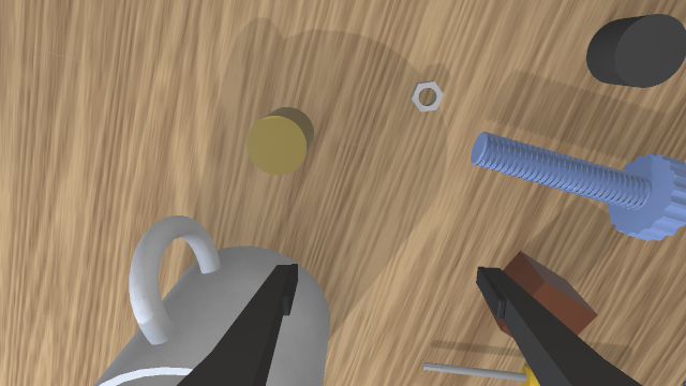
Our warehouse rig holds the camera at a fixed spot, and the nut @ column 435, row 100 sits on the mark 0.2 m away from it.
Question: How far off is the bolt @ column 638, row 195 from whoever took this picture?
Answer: About 0.19 m

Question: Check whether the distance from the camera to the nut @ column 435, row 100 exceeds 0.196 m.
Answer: Yes

